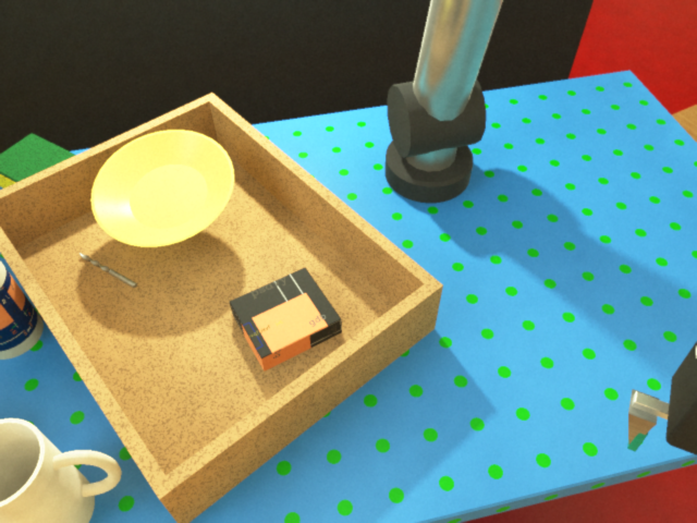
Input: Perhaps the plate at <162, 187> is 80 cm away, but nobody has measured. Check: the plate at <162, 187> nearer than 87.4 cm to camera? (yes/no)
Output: Yes
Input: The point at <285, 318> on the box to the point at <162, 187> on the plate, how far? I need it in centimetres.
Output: 21.1
